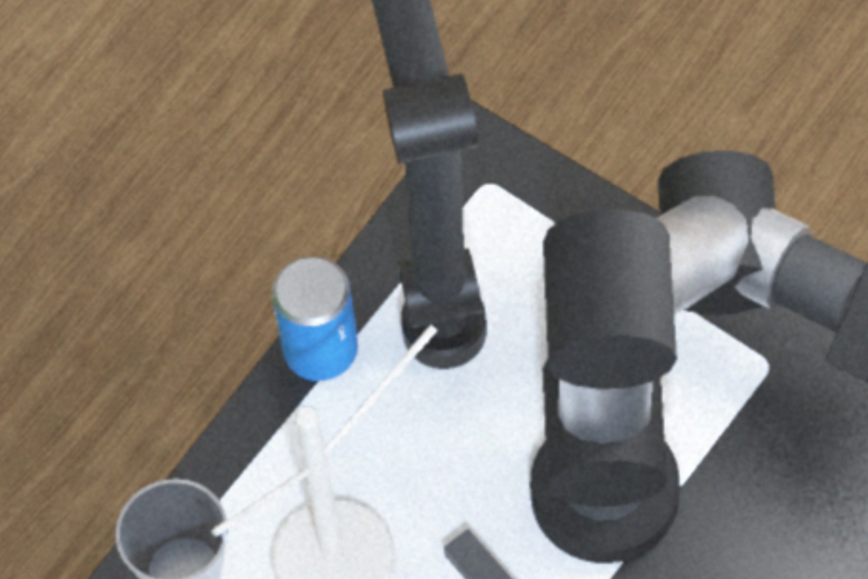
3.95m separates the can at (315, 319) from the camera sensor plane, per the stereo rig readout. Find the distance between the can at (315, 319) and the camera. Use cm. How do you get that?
Distance from the camera = 395.0 cm (given)
There's nothing to calculate: the depth is 395.0 cm.
